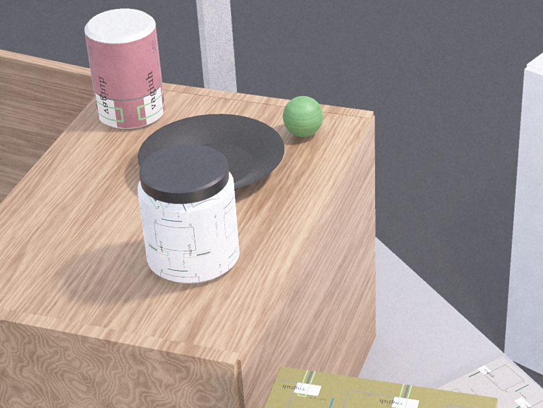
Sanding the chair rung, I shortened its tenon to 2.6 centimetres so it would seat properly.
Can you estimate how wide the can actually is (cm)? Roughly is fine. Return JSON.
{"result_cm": 7}
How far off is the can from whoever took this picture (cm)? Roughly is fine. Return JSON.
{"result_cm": 139}
